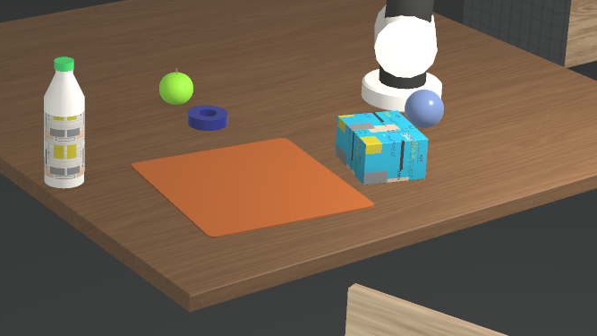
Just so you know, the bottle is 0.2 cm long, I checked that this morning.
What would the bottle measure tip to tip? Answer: I think there's been a mix-up: it looks like 0.2 m, not 0.2 cm.
